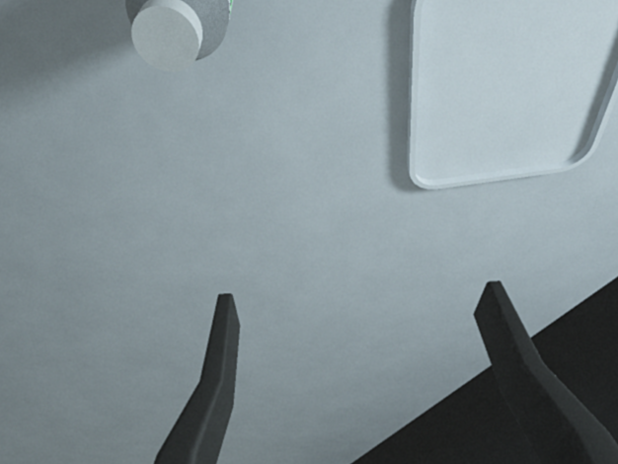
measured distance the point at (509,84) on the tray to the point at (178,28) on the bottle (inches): 10.4
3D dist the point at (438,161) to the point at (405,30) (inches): 4.9
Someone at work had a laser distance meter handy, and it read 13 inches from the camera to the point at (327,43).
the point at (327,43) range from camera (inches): 13
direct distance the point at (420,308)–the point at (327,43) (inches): 14.8
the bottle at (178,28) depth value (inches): 8.1
